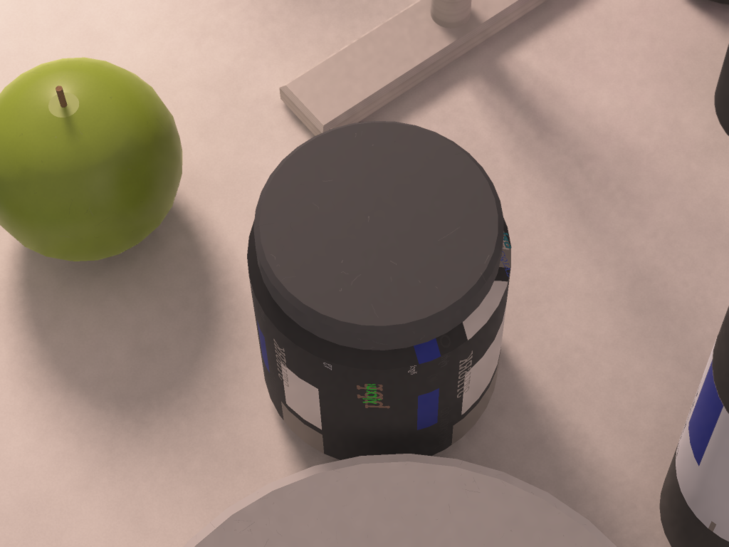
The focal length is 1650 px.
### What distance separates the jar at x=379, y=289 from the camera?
52.9 cm

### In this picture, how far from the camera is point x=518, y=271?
65.3 cm

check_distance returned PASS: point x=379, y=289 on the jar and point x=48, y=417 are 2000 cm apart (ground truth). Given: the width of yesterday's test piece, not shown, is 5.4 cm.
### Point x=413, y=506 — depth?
57.9 cm

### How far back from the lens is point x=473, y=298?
53 cm

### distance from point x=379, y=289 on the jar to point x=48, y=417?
That 2000 cm doesn't fit this picture. I'd estimate 16.5 cm.

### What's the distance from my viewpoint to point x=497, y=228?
53.9 cm

